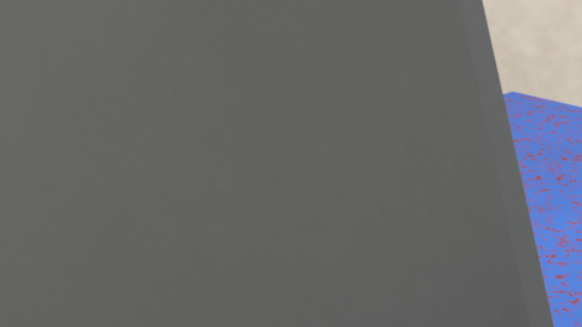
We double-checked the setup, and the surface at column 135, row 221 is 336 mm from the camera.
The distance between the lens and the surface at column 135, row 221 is 336 mm.
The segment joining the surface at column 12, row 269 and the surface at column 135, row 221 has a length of 28 mm.
